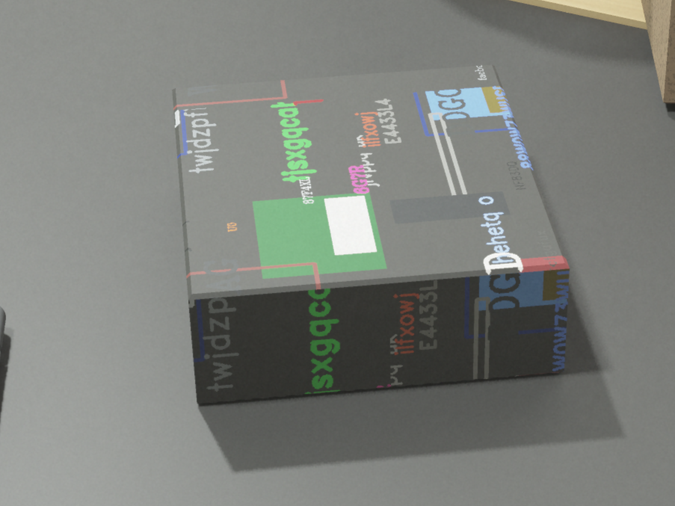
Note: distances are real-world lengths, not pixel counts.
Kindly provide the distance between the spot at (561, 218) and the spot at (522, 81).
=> about 65 millimeters
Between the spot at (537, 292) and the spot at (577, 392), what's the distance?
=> about 23 millimeters
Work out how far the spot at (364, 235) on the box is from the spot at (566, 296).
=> about 42 millimeters
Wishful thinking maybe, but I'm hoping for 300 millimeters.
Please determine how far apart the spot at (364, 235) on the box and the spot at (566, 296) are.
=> about 42 millimeters
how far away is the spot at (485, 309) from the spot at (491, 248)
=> about 12 millimeters
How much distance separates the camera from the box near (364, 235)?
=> about 384 millimeters
